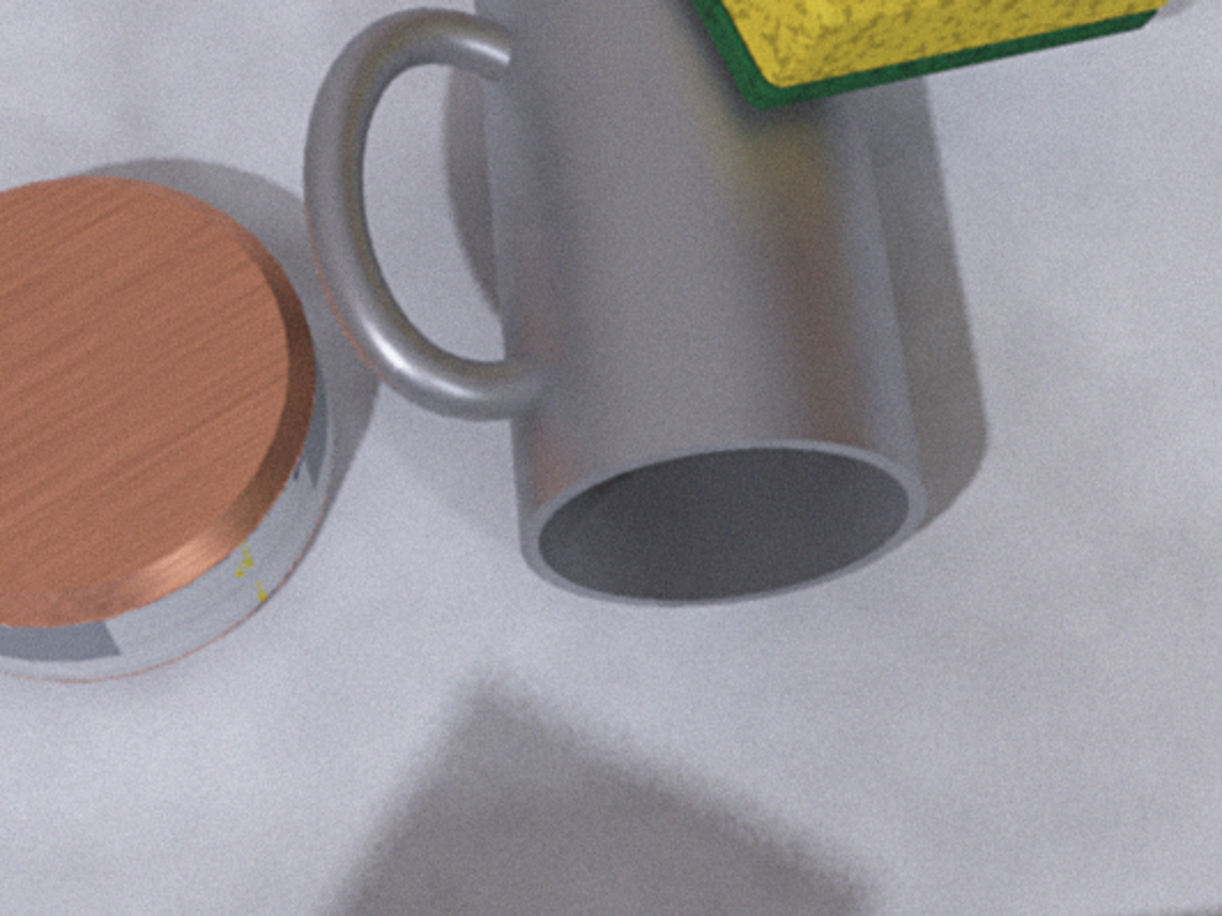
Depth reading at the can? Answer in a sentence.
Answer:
Relative to the camera, the can sits at a depth of 43.3 cm.
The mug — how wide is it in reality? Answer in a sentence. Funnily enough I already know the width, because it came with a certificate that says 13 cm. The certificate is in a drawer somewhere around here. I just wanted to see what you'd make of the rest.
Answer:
In reality, the mug is 13 cm wide.
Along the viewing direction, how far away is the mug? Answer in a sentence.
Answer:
The range from the camera to the mug is 44.2 cm.
